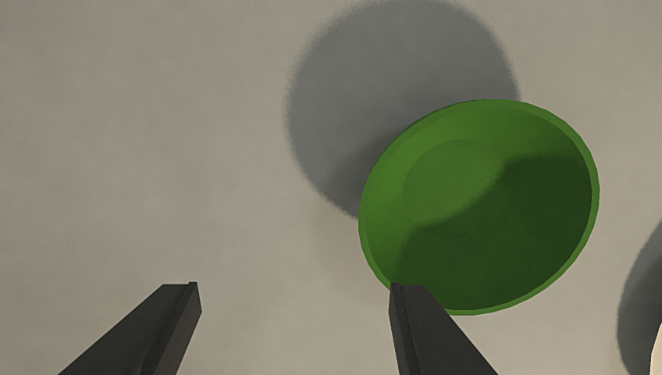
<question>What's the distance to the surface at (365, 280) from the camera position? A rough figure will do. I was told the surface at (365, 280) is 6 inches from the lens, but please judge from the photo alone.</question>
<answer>Looks like 8 inches.</answer>
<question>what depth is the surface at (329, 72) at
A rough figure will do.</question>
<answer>Roughly 7 inches from the viewpoint.</answer>
